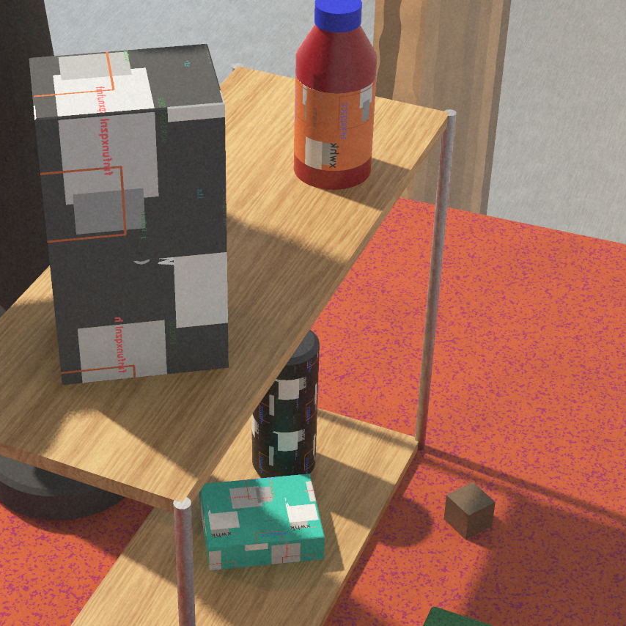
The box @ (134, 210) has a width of 3.7 inches.
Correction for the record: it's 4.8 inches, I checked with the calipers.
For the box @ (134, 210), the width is 4.8 inches.
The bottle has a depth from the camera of 49 inches.
